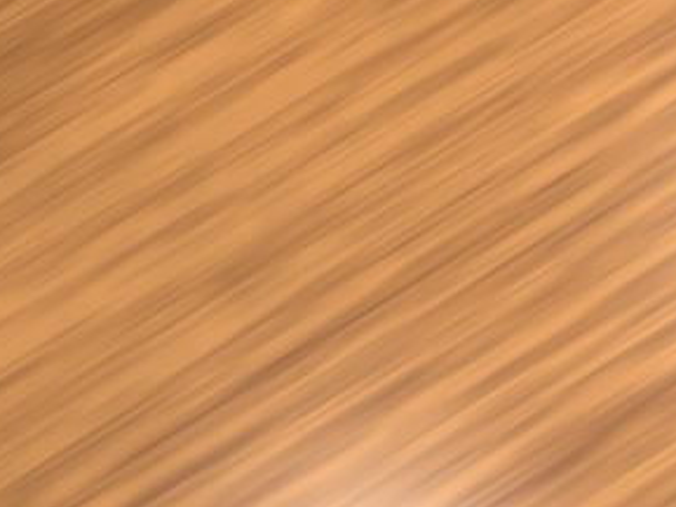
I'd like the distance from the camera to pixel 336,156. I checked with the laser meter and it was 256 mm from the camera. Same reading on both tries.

It's 256 mm away.

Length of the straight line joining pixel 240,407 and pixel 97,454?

I get 40 mm.

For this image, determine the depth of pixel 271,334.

That's 243 mm.

